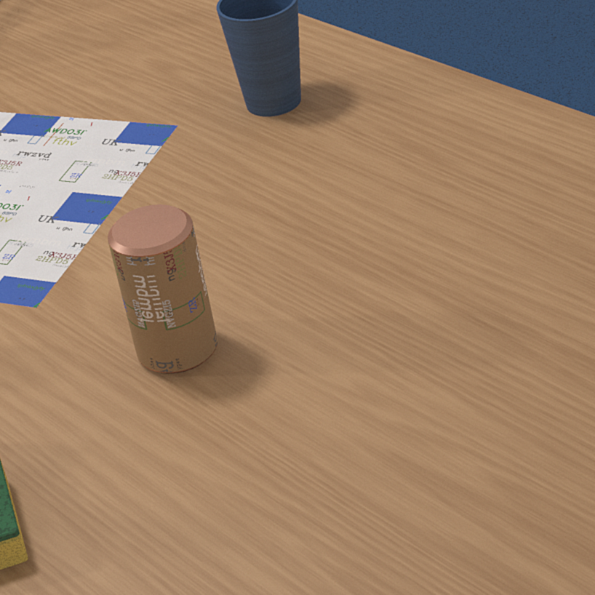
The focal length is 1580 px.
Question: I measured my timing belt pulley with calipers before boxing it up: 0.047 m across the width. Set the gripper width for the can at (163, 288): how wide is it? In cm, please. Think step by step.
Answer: Depth ≈ 121.5 cm
Edges: (122, 297), (204, 280)
Apparent size = sqrt((204 - 122)^2 + (297 - 280)^2) = 84 px
Actual size = depth * apparent size / focal length = 121.5 * 84 / 1580 = 6.5 cm
